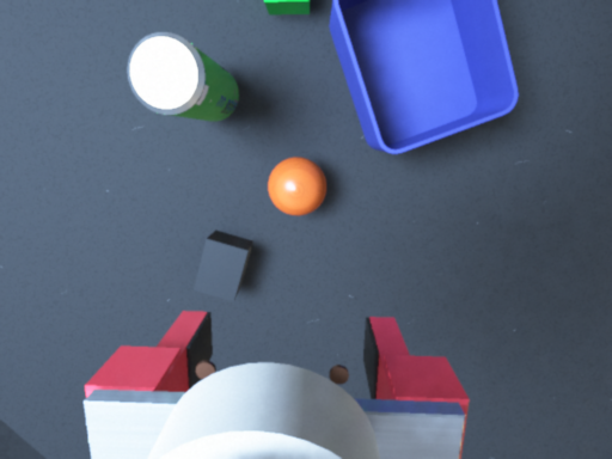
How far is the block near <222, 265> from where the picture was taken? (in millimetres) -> About 395 mm.
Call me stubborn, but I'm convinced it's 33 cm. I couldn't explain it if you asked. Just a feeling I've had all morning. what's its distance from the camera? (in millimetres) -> The depth is 395 mm.
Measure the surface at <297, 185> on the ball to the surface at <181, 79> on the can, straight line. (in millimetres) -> Looks like 135 mm.
